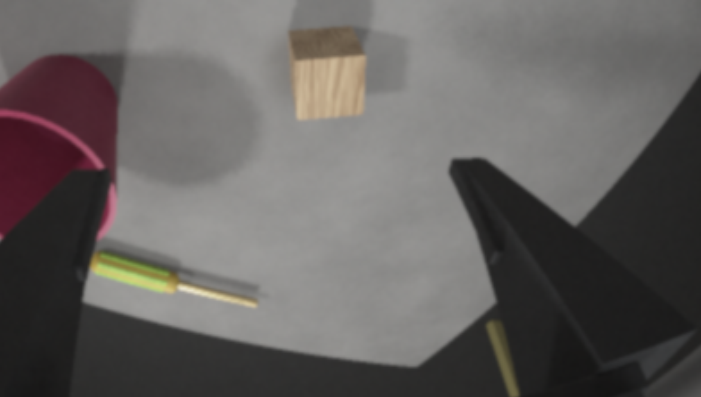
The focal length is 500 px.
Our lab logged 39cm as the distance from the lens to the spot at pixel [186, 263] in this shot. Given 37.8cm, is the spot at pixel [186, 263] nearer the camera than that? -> No
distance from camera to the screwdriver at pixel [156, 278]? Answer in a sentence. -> The range from the camera to the screwdriver at pixel [156, 278] is 37.5cm.
